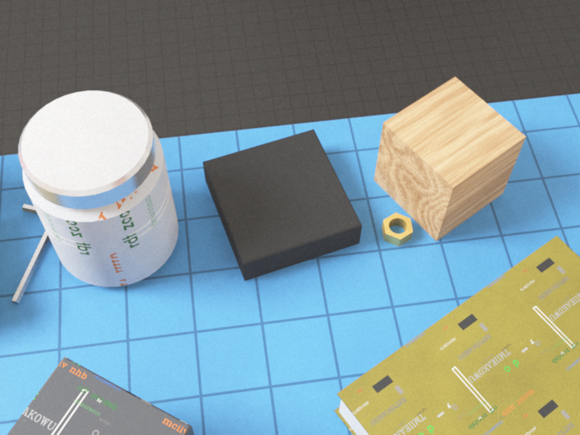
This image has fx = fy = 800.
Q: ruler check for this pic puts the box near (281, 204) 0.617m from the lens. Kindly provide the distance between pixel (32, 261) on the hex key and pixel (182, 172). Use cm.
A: 14
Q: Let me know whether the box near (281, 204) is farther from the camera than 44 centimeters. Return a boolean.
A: true
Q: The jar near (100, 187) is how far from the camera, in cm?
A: 50.6
